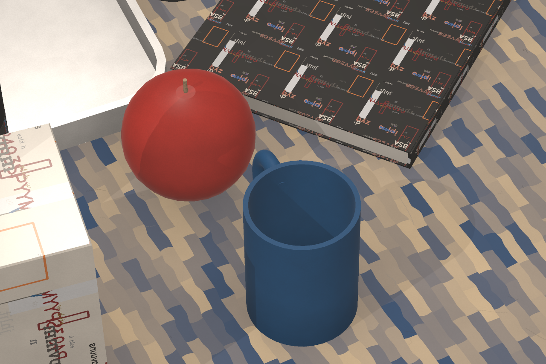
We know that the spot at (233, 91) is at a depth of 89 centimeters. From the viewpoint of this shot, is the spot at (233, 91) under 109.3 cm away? Yes.
